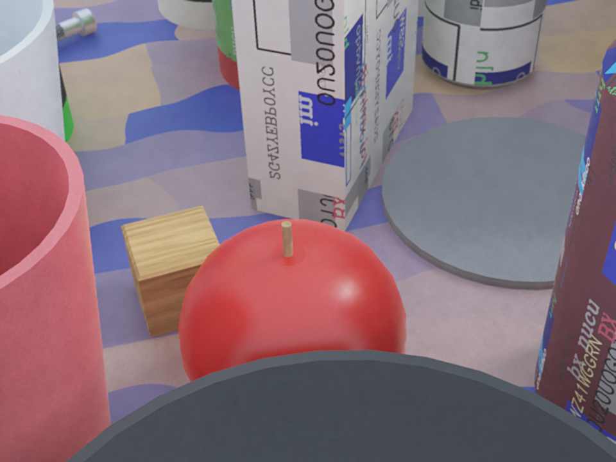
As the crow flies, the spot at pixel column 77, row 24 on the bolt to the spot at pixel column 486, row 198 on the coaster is 229 mm.
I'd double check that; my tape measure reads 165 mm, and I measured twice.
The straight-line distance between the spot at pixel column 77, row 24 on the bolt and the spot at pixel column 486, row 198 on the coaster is 165 mm.
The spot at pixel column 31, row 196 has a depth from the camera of 153 mm.
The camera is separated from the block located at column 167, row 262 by 194 mm.
